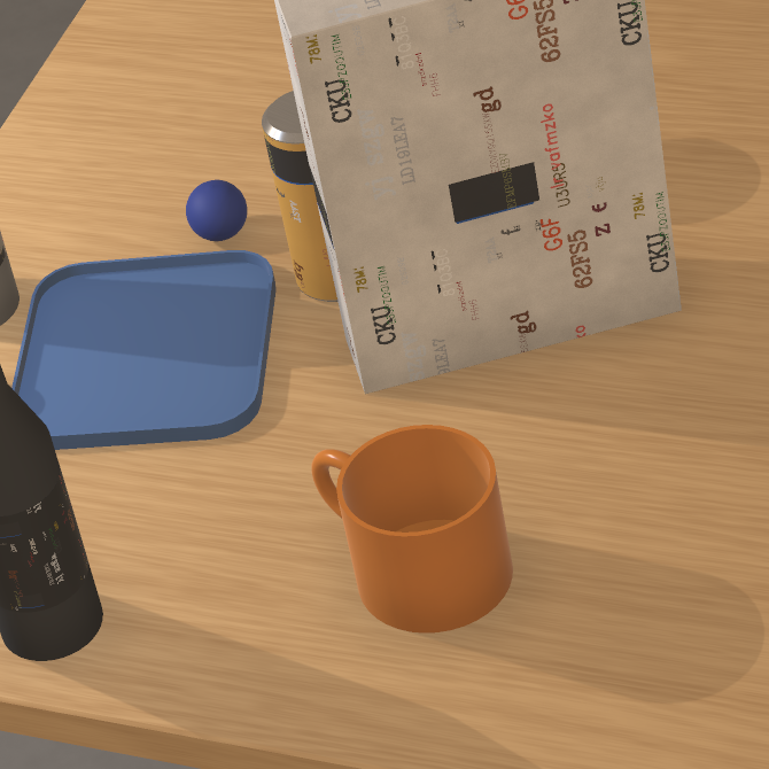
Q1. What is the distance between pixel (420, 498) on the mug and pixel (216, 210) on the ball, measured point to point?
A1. 0.3 m.

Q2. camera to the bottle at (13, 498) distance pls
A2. 1.65 m.

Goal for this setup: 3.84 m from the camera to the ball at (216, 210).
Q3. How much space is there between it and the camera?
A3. 1.96 m.

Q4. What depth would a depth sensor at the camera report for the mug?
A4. 1.73 m.

